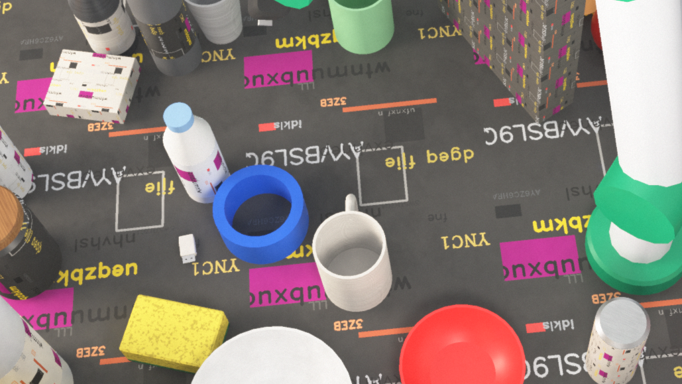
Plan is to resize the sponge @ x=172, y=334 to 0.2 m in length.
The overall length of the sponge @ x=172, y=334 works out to 0.1 m.
